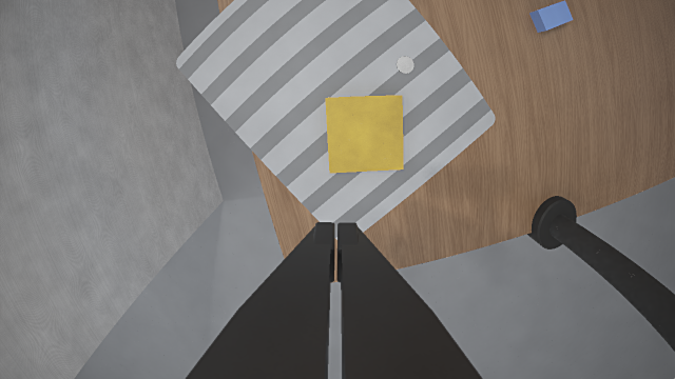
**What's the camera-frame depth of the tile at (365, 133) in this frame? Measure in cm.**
39

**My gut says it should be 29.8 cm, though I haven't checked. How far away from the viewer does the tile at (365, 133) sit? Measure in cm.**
39

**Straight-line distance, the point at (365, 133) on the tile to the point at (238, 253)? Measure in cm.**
97.2

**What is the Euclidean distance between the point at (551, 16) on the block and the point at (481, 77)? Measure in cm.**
15.4

